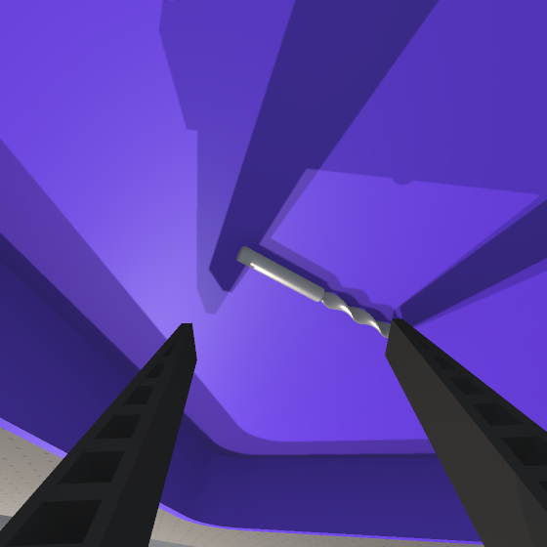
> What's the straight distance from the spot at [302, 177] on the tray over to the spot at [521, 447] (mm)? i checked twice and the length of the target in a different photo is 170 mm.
77
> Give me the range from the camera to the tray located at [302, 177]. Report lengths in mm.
77
